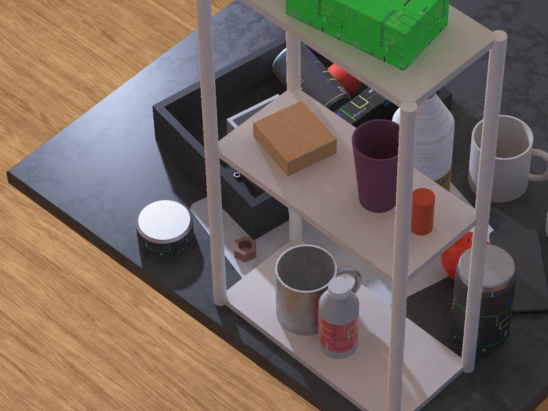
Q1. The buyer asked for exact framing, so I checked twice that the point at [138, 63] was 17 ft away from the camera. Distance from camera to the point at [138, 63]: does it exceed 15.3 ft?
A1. Yes

